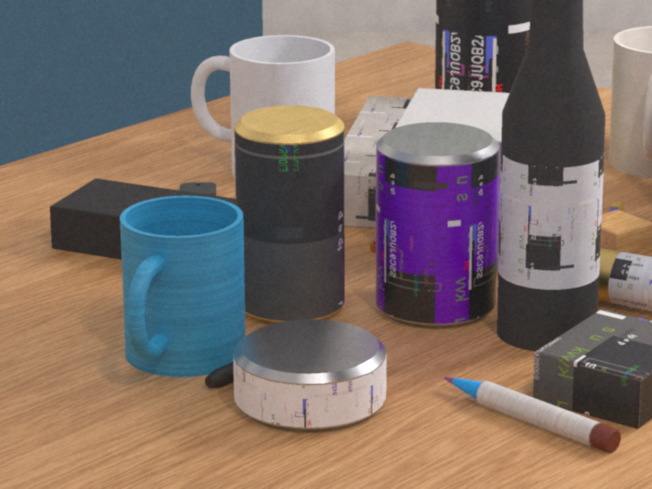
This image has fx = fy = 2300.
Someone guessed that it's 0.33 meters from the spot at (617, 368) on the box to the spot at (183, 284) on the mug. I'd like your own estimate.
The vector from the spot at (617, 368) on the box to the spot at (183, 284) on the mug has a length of 0.25 meters.
